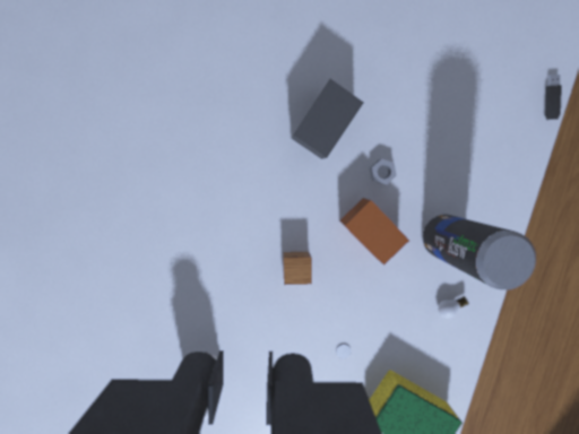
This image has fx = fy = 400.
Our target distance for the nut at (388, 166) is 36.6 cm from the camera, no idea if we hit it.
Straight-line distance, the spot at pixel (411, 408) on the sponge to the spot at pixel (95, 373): 37.3 cm.
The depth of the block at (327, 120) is 40.5 cm.
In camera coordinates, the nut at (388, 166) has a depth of 45.3 cm.
